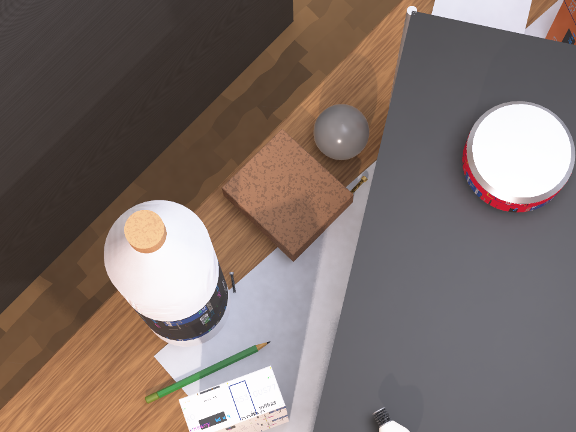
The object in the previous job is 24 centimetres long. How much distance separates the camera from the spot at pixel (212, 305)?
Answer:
~103.8 centimetres
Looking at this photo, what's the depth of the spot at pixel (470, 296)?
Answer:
~92.5 centimetres
